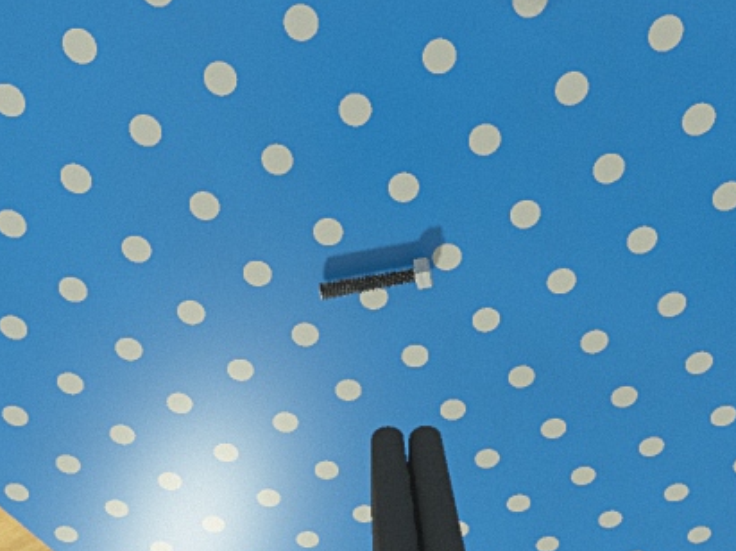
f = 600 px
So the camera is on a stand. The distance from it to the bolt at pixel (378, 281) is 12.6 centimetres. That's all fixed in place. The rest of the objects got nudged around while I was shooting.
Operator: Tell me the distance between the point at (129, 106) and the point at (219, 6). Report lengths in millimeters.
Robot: 26 mm
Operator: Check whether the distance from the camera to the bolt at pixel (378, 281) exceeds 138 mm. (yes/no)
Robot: no
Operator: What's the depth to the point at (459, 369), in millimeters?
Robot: 142 mm
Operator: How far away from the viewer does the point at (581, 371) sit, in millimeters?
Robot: 142 mm
